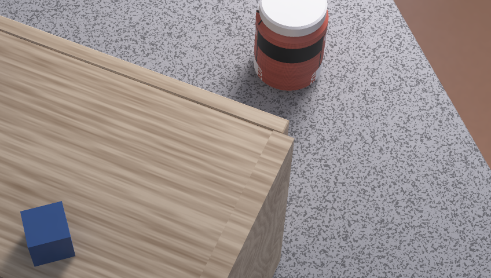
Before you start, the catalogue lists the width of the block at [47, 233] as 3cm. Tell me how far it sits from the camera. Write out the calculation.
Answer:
Real size ≈ 3.0 cm (from the question)
Edges: (26, 239), (68, 228)
Size in pixels = √((68 - 26)² + (239 - 228)²) = 43 px
Focal length ≈ 1010 px
Distance = focal length × real size / size in pixels = 1010 × 3.0 / 43 = 70.5 cm
